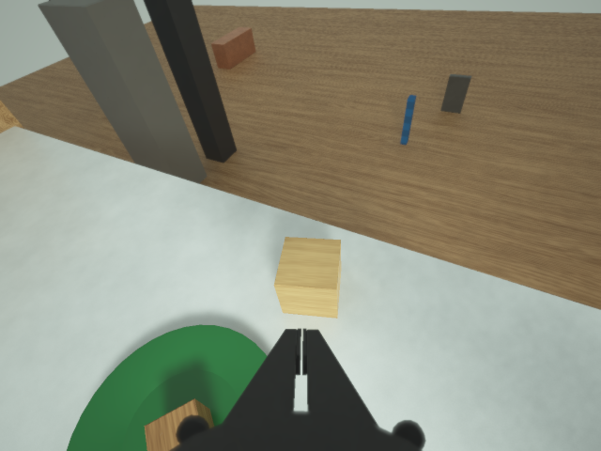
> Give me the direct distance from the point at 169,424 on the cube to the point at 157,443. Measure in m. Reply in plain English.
It's about 0.012m.
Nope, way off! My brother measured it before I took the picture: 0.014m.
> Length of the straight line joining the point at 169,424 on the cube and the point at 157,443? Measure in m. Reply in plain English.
Using the given value, 0.014m.
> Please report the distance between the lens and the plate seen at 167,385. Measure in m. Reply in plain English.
It's 0.301m away.
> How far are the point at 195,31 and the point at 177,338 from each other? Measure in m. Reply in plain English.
It comes to 1.913m.
